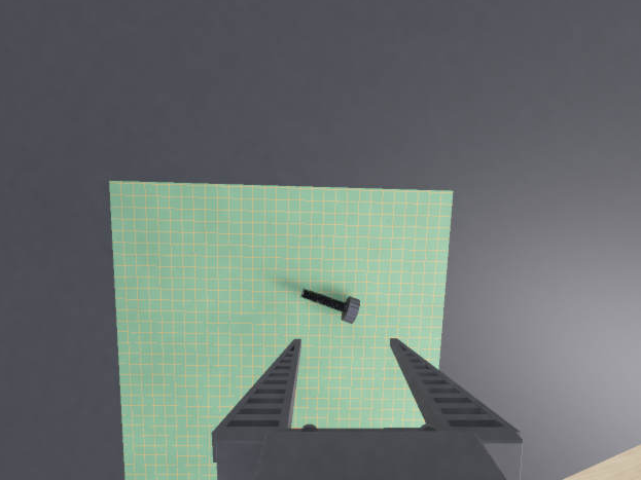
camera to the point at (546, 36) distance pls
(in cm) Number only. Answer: 22
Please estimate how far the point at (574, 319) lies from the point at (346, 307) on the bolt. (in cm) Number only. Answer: 18.7
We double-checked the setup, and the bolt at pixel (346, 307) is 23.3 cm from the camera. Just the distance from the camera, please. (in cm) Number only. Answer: 23.3
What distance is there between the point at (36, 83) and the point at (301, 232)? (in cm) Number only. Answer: 22.4
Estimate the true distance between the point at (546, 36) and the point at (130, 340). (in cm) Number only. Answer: 40
